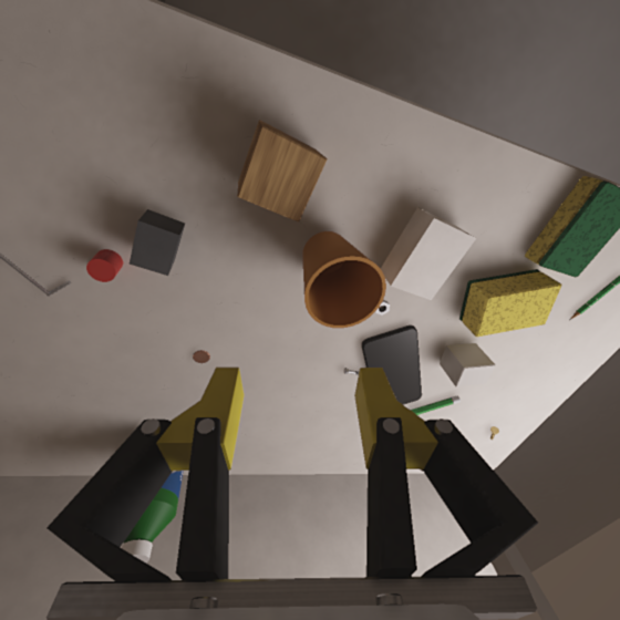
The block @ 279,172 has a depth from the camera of 230 millimeters.
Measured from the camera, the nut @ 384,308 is 379 millimeters away.
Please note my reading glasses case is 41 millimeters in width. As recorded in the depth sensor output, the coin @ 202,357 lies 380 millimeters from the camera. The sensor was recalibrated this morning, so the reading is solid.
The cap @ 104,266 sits 279 millimeters from the camera.
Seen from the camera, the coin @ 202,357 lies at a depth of 380 millimeters.
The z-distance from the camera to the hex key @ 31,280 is 295 millimeters.
